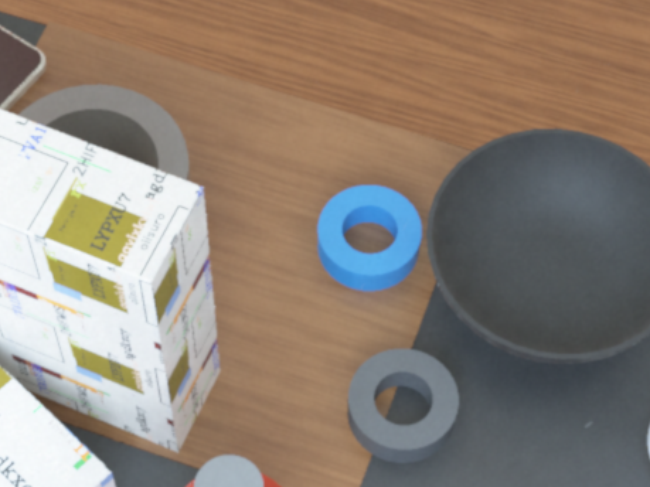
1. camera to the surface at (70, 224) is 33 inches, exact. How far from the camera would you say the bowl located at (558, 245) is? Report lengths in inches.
43
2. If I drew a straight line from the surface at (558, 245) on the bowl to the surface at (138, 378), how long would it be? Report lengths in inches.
12
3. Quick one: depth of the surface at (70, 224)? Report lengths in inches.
33
